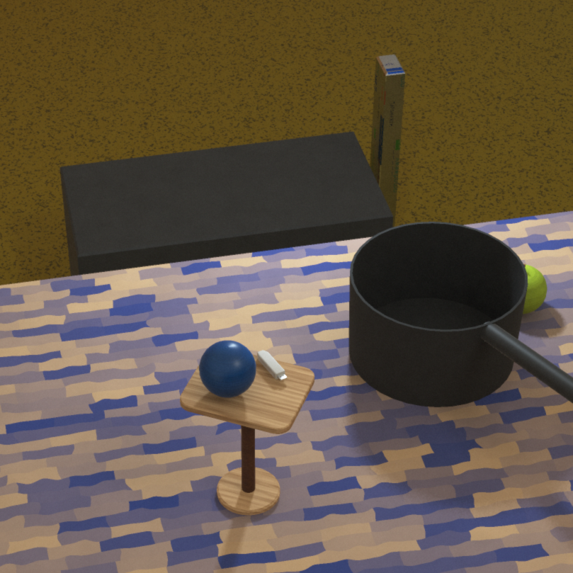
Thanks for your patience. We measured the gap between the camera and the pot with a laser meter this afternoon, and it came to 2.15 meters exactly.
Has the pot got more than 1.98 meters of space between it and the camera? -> yes
